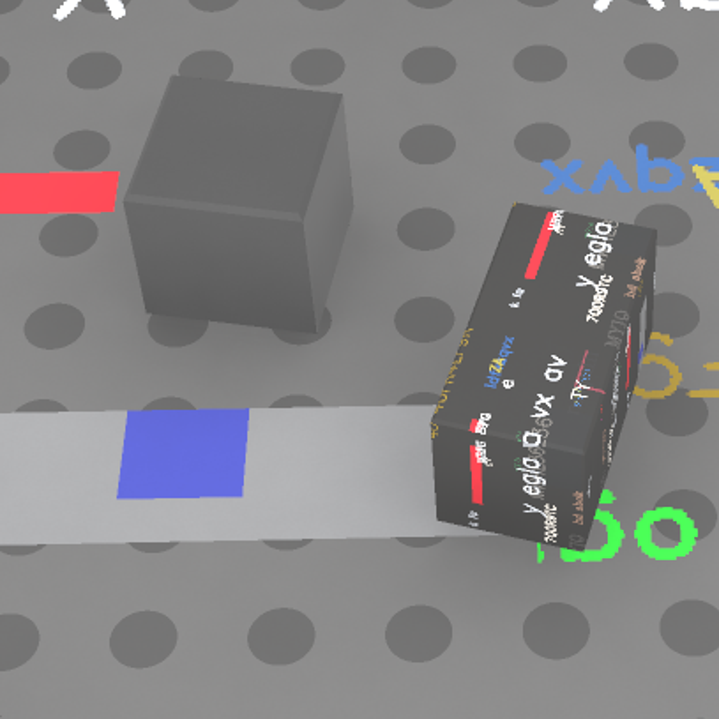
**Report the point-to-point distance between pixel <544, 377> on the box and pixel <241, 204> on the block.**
0.087 meters.

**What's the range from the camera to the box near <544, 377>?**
0.513 meters.

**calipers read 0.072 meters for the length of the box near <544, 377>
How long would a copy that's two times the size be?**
0.144 meters.

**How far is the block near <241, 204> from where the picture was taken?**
0.502 meters.

